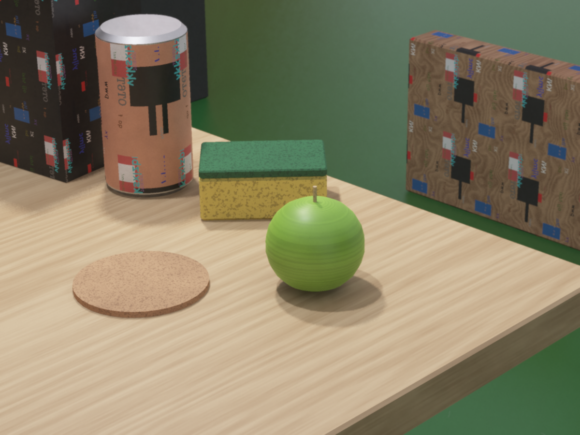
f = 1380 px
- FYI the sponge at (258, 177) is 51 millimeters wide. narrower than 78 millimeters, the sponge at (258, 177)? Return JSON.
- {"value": true}
